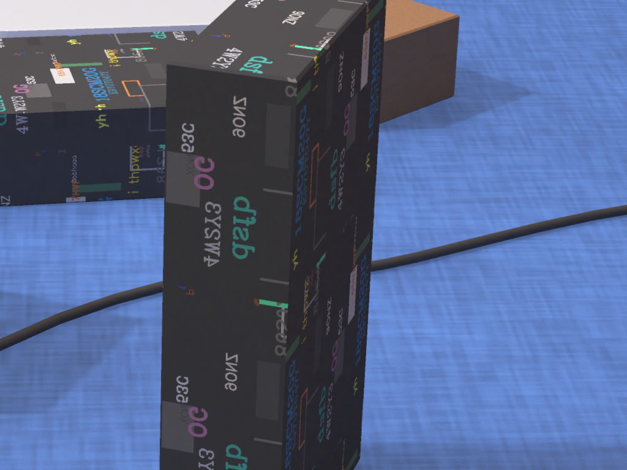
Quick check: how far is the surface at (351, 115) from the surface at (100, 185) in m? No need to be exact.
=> 0.28
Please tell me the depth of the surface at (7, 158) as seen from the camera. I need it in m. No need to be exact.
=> 0.92
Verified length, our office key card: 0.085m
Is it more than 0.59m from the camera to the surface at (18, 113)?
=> Yep.
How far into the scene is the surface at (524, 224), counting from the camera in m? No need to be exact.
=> 0.93
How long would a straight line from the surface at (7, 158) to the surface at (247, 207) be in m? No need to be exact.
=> 0.31
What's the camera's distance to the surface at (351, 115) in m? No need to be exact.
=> 0.67
